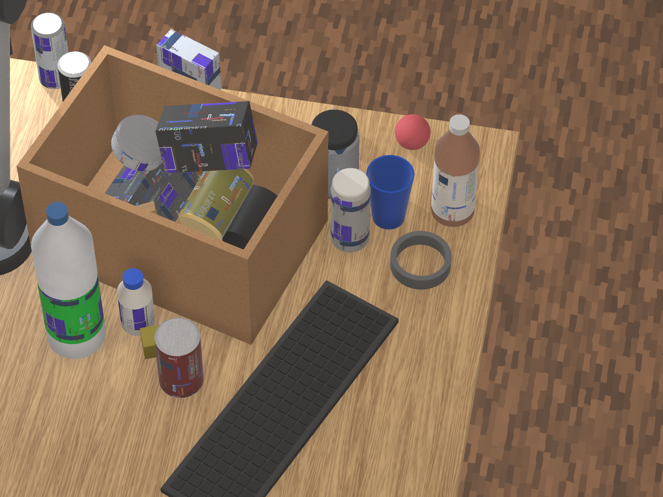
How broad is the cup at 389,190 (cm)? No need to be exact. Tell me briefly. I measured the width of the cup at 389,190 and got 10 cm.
The cup at 389,190 has a width of 10 cm.

